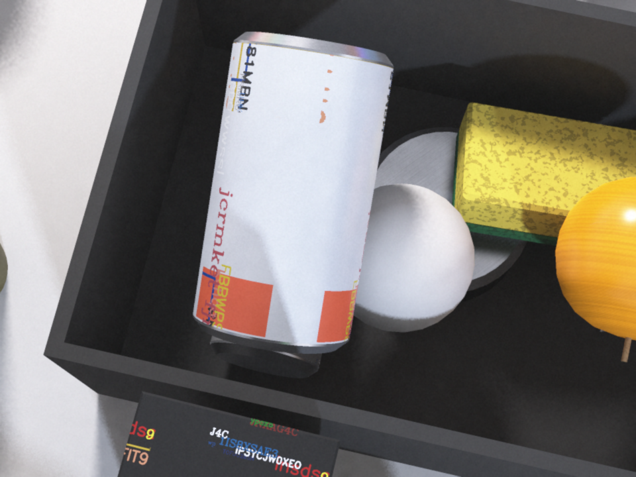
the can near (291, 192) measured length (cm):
12.1
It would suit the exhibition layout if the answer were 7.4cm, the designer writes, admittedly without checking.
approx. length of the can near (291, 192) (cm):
12.1
